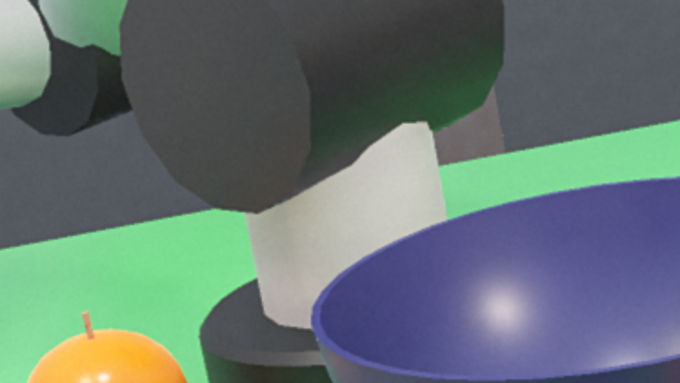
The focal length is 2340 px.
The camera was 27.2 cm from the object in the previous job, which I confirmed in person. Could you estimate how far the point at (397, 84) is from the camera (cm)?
About 86.2 cm
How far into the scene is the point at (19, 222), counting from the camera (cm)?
About 391.3 cm
